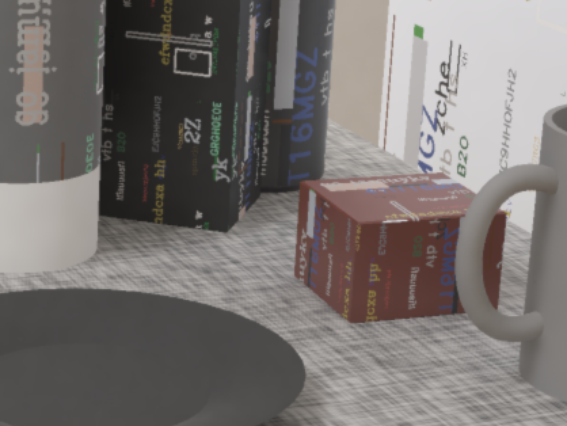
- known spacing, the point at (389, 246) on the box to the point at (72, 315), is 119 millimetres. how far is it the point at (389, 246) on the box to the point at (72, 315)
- 119 millimetres
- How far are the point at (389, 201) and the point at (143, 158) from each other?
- Approximately 126 millimetres
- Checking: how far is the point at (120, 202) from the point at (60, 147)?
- Approximately 82 millimetres
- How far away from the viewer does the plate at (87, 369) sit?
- Approximately 691 millimetres
